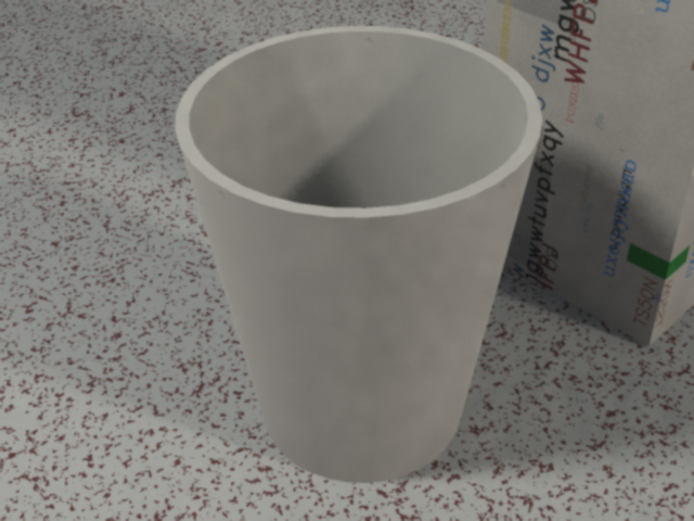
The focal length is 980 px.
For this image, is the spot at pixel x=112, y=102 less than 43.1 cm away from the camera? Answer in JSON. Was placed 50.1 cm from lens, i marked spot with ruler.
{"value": false}

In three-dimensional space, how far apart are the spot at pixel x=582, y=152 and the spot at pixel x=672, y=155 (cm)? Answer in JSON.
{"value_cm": 3.4}

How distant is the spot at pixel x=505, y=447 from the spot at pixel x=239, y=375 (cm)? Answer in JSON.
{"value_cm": 9.7}

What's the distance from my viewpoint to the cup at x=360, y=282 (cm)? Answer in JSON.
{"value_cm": 24.4}

